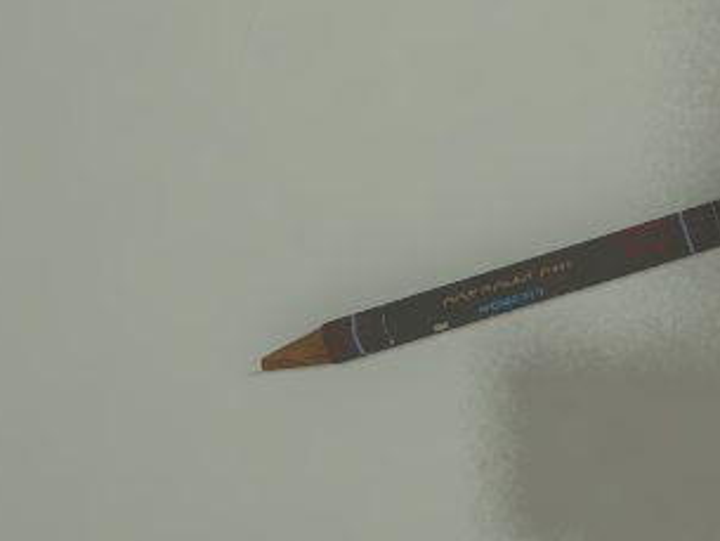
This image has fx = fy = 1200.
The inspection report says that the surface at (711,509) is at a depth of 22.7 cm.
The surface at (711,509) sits 22.7 cm from the camera.
